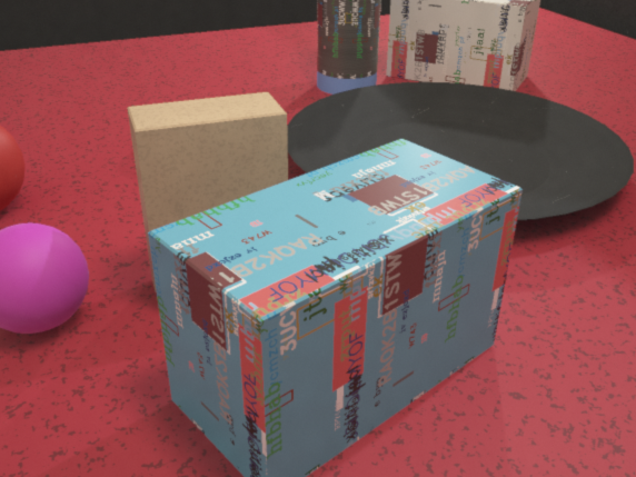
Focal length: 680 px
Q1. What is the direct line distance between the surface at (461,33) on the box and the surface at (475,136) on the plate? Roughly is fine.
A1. Close to 13 cm.

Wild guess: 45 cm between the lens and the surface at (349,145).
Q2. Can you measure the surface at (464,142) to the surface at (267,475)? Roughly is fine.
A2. approx 33 cm

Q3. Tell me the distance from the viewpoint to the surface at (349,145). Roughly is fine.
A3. Its depth is about 48 cm.

